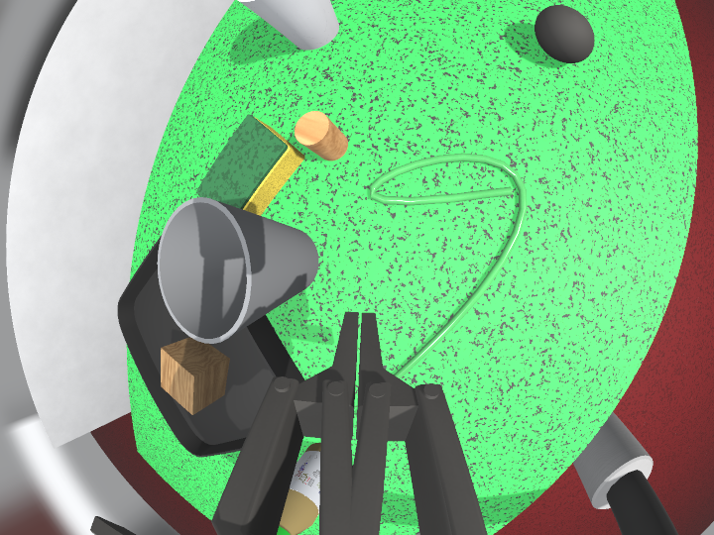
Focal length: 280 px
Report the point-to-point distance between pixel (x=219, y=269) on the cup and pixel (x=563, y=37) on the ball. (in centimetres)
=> 34
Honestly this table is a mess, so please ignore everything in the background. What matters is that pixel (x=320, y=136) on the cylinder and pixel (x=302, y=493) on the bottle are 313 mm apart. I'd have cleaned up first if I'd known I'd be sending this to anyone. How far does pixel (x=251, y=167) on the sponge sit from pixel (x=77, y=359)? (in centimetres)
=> 62.2
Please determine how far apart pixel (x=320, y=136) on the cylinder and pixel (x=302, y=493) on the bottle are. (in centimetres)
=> 31.3
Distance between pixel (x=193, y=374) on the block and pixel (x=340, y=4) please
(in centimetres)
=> 45.3
